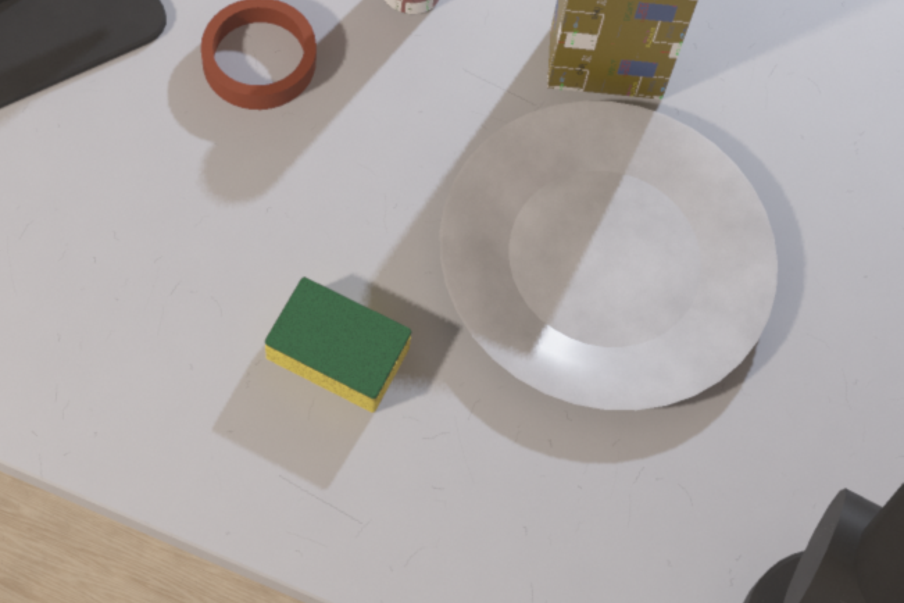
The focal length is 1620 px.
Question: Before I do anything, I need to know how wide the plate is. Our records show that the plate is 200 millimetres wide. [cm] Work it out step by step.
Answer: Actual size = 20.0 cm (from the question)
Answer: 20.0 cm
